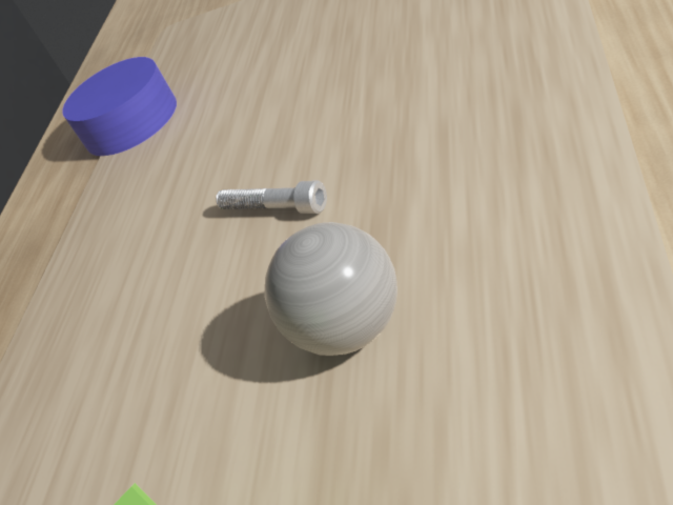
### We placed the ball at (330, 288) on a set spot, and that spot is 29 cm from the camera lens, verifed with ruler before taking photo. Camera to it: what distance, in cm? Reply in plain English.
In camera coordinates, the ball at (330, 288) has a depth of 29 cm.

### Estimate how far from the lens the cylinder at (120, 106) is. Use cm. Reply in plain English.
The cylinder at (120, 106) is at a depth of 51 cm.

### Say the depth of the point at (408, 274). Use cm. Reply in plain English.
Measured from the camera, the point at (408, 274) is 35 cm away.

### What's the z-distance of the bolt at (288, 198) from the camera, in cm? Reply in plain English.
The depth of the bolt at (288, 198) is 40 cm.

